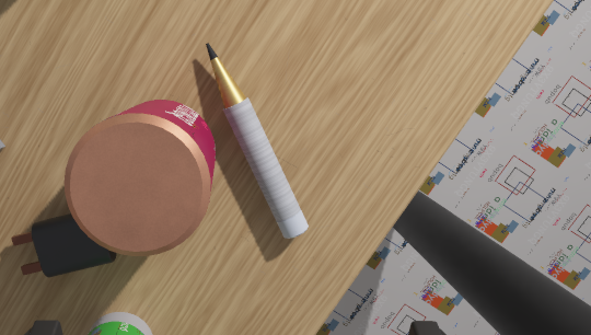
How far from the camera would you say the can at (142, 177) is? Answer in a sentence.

The depth at the can at (142, 177) is 26.2 cm.

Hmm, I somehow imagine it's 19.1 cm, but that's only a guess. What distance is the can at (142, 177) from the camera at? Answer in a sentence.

The depth at the can at (142, 177) is 26.2 cm.

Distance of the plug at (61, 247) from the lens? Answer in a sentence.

The depth of the plug at (61, 247) is 35.3 cm.

